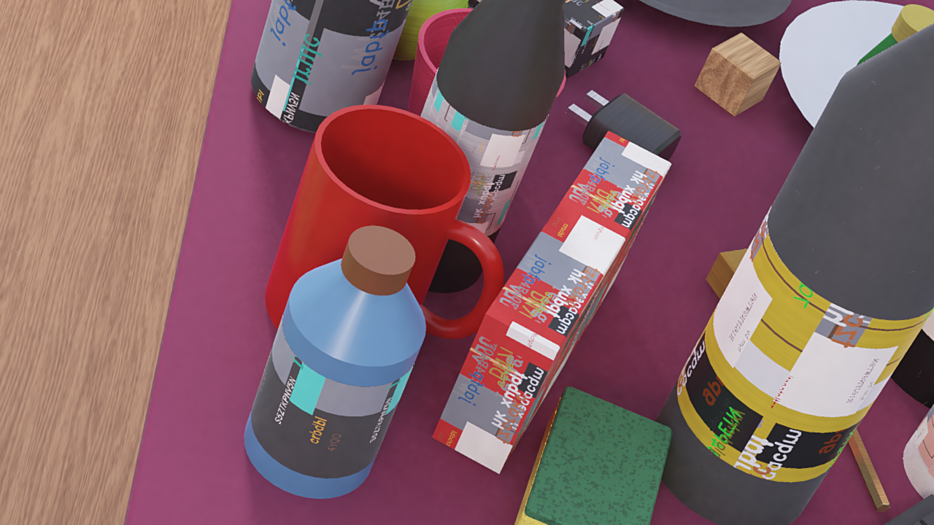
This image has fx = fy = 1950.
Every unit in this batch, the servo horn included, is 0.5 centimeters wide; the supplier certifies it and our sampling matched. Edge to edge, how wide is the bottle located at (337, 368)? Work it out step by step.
Distance from the camera ≈ 86.8 cm
Endpoints: (276, 335), (404, 386)
Apparent span = √((404 − 276)² + (386 − 335)²) = 138 px
Actual span = distance from the camera × apparent span / focal length = 86.8 × 138 / 1950 = 6.1 cm
